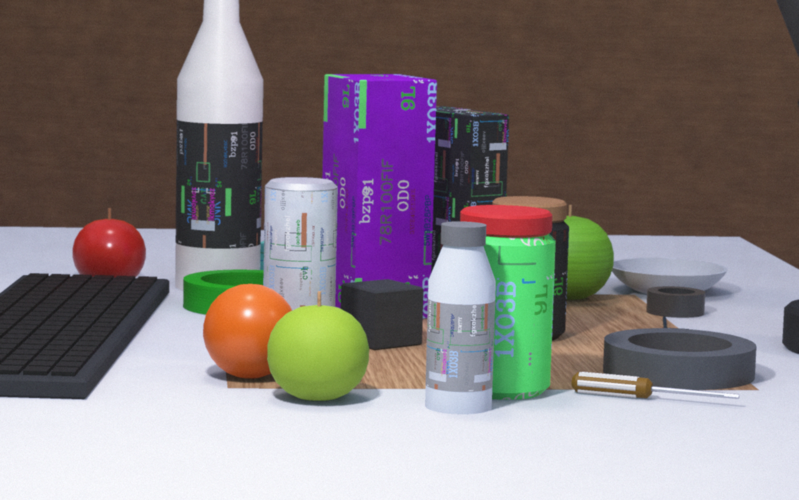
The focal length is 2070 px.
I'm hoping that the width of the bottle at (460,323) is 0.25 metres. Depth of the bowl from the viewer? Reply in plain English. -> The z-distance from the camera to the bowl is 1.94 metres.
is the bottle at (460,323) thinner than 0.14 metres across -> yes
